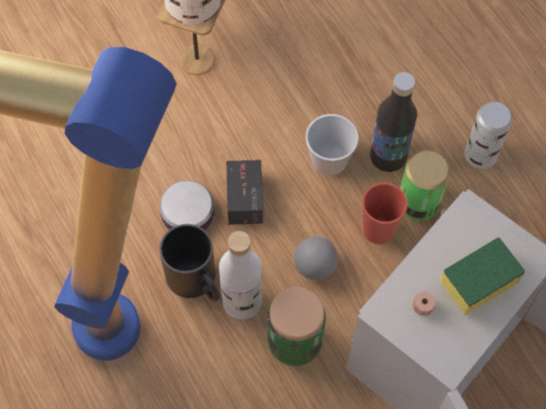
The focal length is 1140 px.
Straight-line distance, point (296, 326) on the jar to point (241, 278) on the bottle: 4 inches.
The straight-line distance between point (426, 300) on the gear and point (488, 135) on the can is 14.4 inches.
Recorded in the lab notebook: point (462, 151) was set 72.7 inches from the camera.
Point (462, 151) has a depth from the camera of 72.7 inches.
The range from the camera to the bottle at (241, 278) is 62.4 inches.
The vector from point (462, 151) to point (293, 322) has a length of 18 inches.
